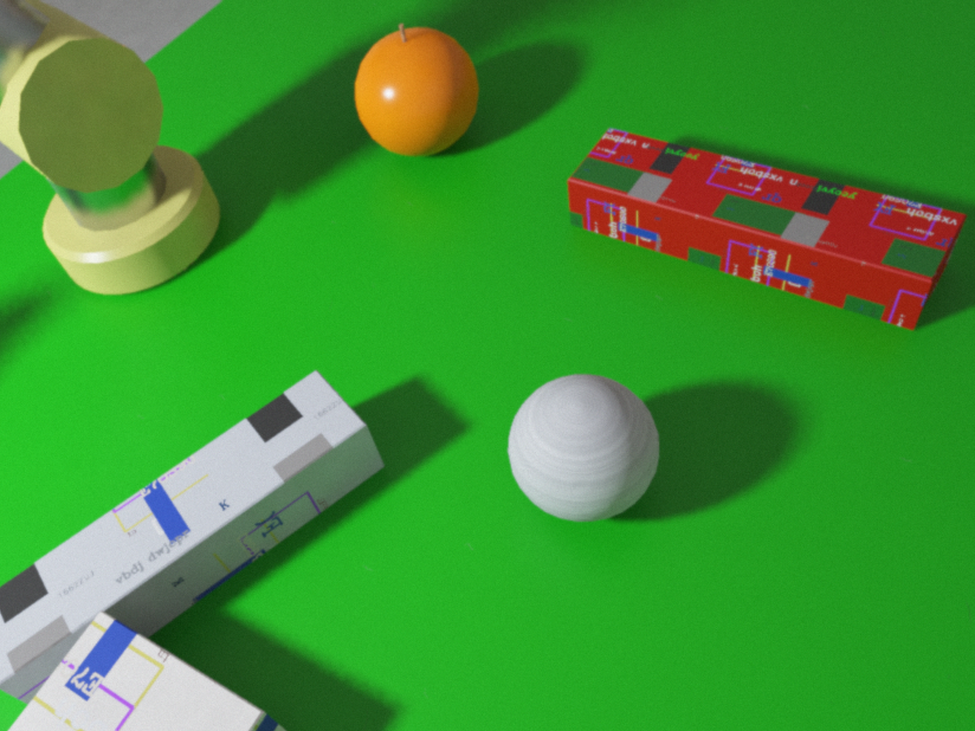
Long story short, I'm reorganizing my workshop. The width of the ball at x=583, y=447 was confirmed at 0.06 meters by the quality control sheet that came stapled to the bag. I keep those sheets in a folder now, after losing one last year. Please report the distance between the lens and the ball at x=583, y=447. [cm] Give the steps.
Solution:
True size = 6.0 cm (from the question)
Edge pixels: (509, 447), (658, 447)
Size in the image = 658 - 509 = 149 px
Focal length ≈ 870 px
Distance = focal length * true size / size in the image = 870 * 6.0 / 149 = 35.0 cm
